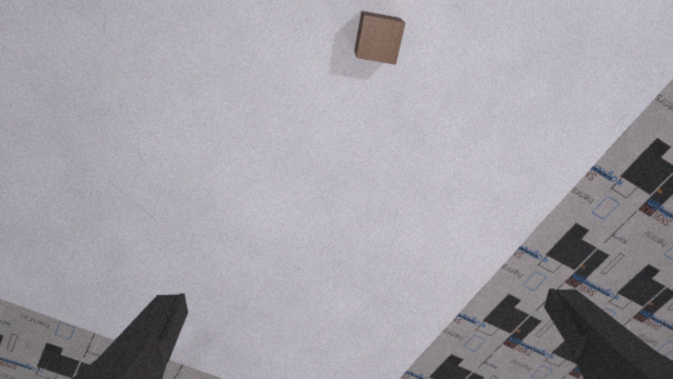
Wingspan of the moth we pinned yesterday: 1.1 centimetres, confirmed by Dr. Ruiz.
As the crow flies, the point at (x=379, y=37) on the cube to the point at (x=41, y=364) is 165.7 centimetres.
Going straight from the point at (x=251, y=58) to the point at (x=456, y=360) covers 141.7 centimetres.
